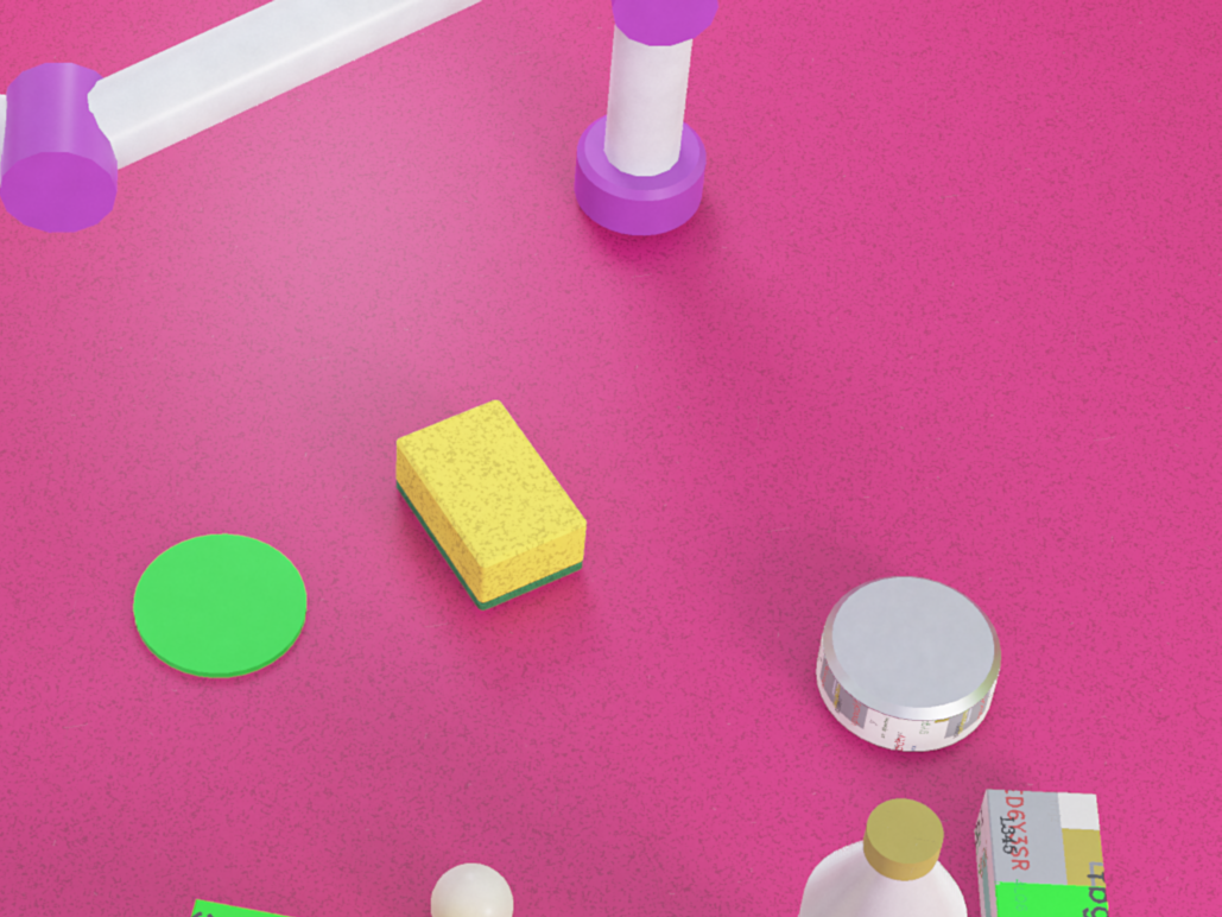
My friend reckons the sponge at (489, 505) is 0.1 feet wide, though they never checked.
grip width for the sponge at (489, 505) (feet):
0.2
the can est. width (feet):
0.3
